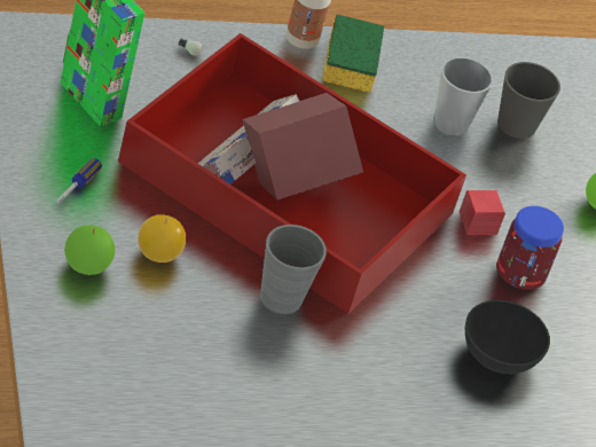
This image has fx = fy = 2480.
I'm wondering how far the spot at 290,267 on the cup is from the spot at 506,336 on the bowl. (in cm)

Roughly 32 cm

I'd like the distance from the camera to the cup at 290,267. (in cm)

Roughly 309 cm

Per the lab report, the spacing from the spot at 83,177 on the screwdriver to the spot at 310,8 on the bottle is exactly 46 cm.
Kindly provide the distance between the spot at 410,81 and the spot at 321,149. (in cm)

Roughly 35 cm

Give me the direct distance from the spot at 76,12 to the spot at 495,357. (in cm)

Roughly 72 cm

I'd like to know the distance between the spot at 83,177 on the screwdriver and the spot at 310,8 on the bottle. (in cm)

46 cm

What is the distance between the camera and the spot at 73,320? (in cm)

Roughly 310 cm

